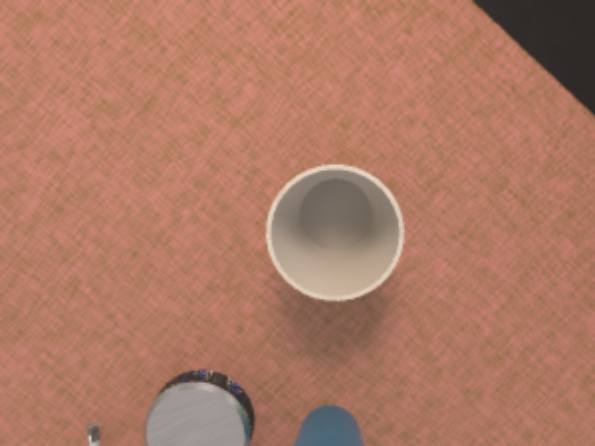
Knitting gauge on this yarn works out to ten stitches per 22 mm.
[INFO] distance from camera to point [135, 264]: 551 mm
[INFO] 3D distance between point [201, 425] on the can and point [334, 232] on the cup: 182 mm
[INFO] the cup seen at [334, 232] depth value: 533 mm
